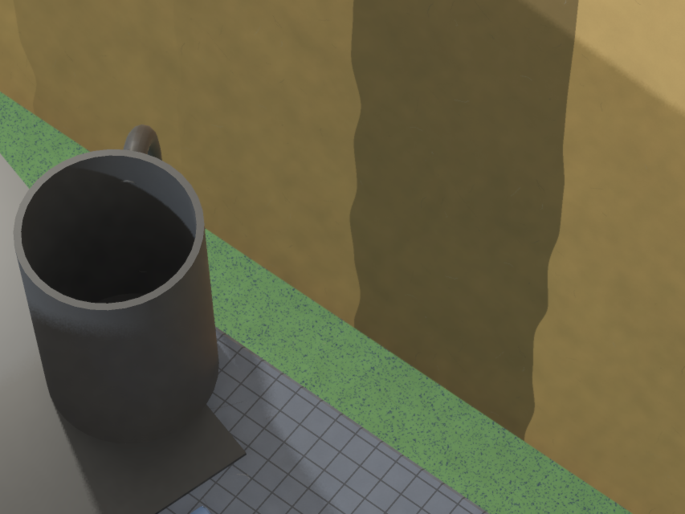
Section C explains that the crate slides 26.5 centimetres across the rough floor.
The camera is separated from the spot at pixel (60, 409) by 100.7 centimetres.
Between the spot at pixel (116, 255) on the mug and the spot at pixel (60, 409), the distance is 6.9 centimetres.
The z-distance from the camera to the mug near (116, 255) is 101 centimetres.
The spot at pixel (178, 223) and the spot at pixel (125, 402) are 7.6 centimetres apart.
